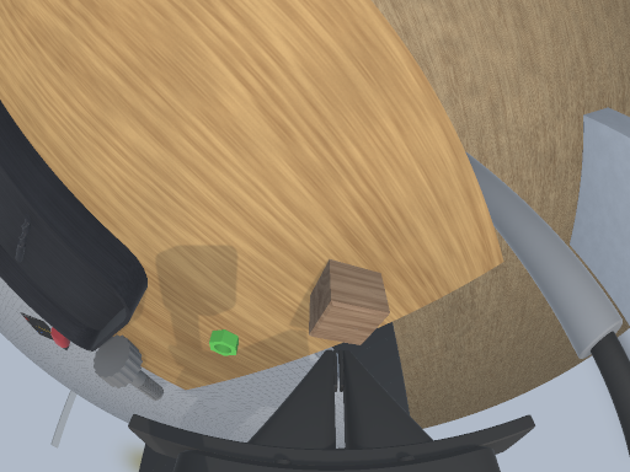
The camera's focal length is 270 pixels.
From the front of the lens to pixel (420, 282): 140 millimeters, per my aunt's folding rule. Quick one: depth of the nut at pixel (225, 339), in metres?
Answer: 0.165
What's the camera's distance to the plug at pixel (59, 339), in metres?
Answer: 0.196
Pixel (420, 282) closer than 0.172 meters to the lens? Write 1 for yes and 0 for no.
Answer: 1
